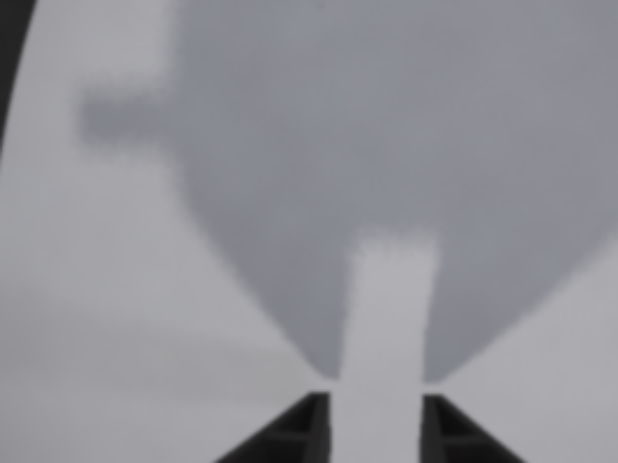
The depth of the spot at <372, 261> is 0.094 m.
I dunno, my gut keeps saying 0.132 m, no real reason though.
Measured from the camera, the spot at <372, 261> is 0.094 m away.
